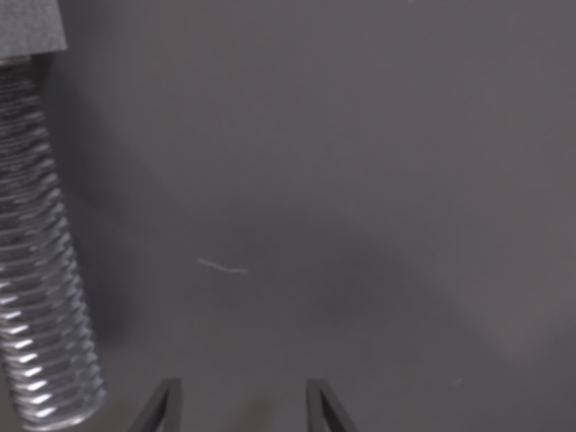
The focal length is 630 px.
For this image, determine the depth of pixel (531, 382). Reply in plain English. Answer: It's about 14.4 cm away.
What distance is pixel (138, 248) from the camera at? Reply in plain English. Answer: 14.2 cm from the camera.
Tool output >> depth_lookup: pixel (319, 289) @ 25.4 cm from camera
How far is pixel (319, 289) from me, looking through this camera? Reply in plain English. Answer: 25.4 cm, as you mentioned.
